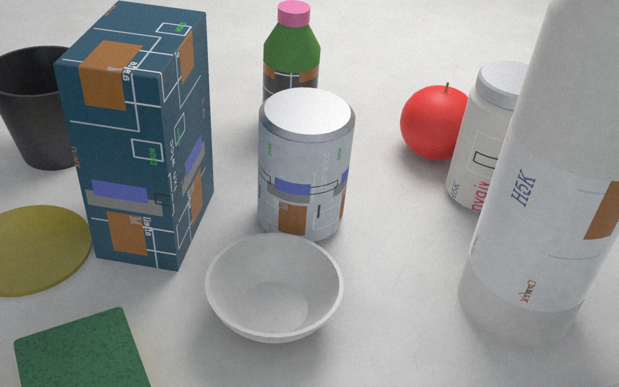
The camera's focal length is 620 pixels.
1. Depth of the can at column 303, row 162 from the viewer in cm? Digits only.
45.6
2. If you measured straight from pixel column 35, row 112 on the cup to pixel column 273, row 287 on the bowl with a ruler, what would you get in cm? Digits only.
24.8
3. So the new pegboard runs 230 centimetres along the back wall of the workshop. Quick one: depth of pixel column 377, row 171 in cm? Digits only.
59.8
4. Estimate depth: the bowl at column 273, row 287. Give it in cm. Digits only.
47.2
